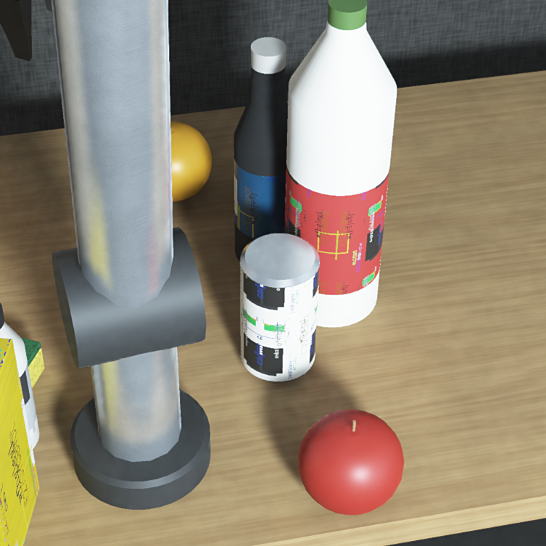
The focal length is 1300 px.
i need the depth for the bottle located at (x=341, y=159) Approx. 105.8 centimetres.
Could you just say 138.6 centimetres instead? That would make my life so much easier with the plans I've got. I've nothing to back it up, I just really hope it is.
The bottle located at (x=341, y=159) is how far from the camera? Approx. 105.8 centimetres.
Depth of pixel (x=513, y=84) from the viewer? Approx. 147.7 centimetres.
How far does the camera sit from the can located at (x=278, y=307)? Approx. 107 centimetres.
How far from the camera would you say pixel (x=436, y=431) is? Approx. 109.8 centimetres.
